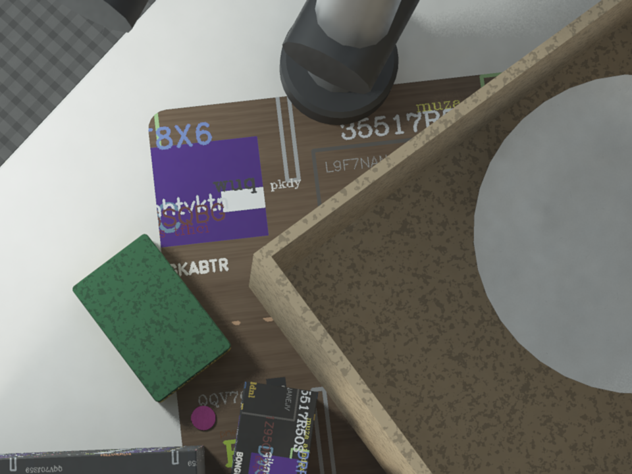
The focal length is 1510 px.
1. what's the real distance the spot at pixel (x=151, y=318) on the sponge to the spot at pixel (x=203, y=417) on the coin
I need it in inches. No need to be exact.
4in
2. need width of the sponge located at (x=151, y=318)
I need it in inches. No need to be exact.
3in
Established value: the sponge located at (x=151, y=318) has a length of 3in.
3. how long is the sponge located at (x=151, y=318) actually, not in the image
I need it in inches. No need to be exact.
3in
